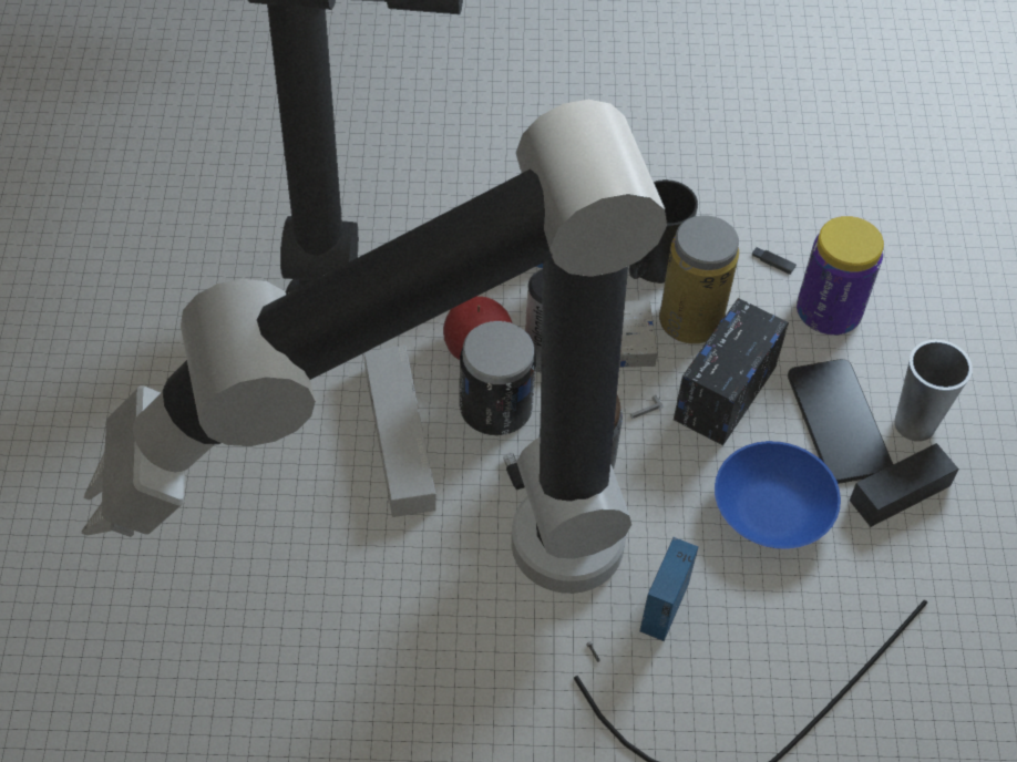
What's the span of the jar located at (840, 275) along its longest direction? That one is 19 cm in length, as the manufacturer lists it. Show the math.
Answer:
Real size = 19.0 cm (given)
No estimate is needed, so the answer is 19.0 cm.
